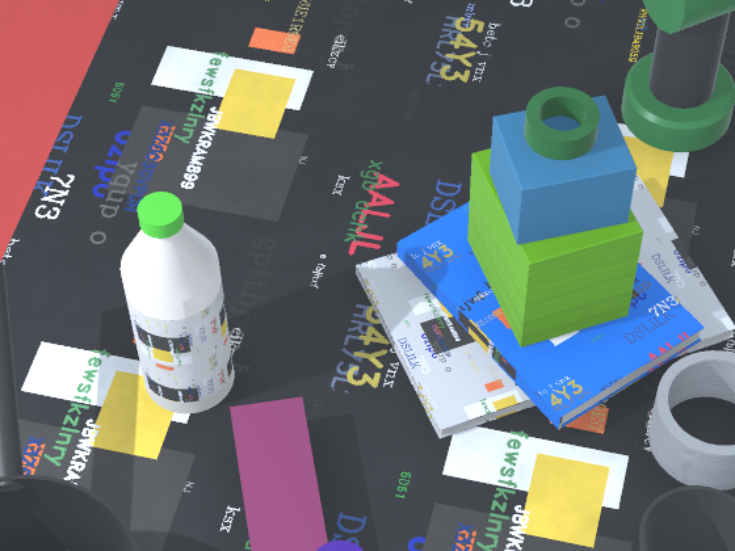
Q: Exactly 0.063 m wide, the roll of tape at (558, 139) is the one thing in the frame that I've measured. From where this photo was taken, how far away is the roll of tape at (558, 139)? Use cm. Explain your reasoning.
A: Real size = 6.3 cm, as given
Opposite edges: (525, 120), (598, 126)
Apparent size = √((598 − 525)² + (126 − 120)²) = 73 px
Focal length ≈ 1720 px
Depth = focal length × real size / apparent size = 1720 × 6.3 / 73 = 148.4 cm
